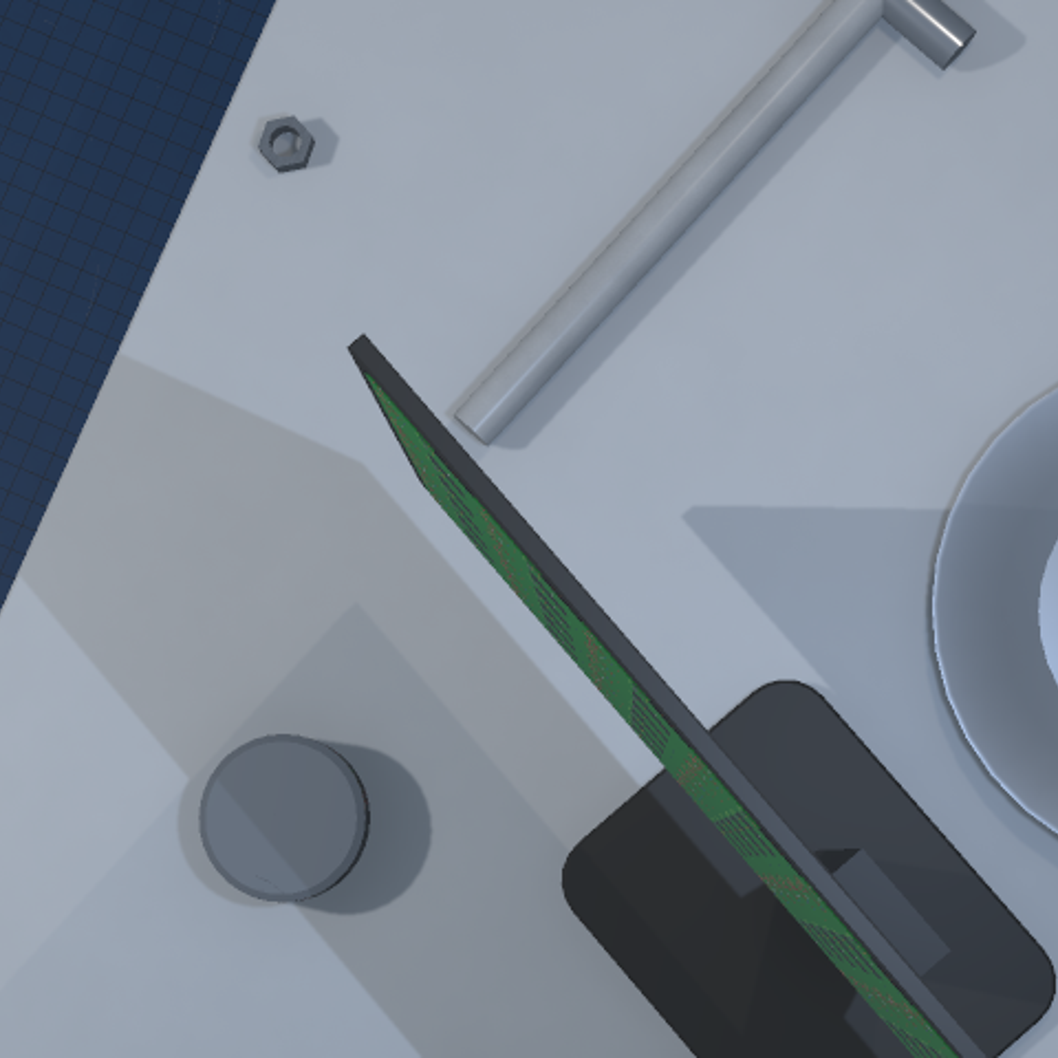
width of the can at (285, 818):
9 centimetres
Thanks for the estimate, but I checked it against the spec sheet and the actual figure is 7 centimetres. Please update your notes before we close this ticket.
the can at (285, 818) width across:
7 centimetres
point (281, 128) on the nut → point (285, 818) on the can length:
30 centimetres
